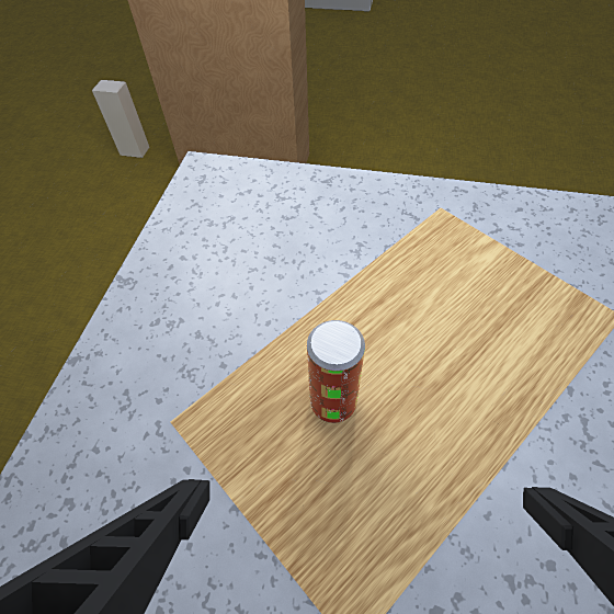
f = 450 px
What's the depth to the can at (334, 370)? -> 392 millimeters
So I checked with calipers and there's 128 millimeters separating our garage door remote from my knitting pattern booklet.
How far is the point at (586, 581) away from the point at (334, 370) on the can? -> 301 millimeters
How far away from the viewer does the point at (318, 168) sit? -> 757 millimeters
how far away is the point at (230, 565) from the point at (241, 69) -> 1433 millimeters
